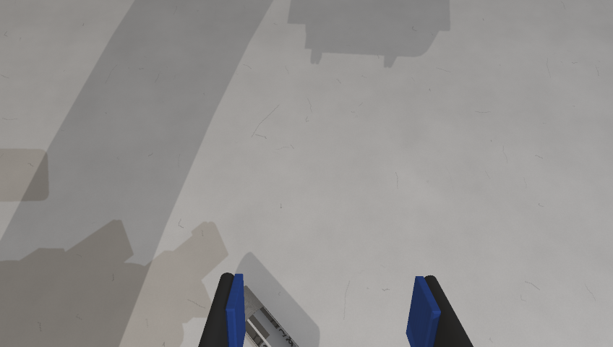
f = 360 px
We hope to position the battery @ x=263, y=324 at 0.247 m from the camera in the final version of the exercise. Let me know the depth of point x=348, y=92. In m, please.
0.323
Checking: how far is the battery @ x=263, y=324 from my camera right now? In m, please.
0.214
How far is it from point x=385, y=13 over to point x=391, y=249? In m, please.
0.25
